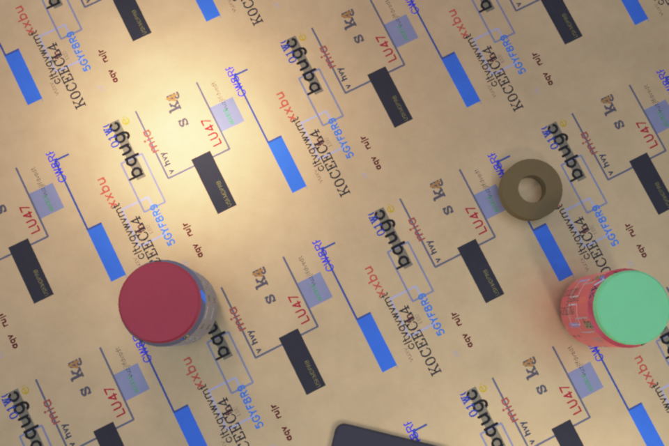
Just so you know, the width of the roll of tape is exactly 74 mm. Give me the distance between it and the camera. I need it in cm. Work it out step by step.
Actual size = 7.4 cm, as given
Edges: (501, 204), (558, 175)
Size in the image = sqrt((558 - 501)^2 + (204 - 175)^2) = 64 px
Focal length ≈ 880 px
Depth = focal length * actual size / size in the image = 880 * 7.4 / 64 = 101.8 cm
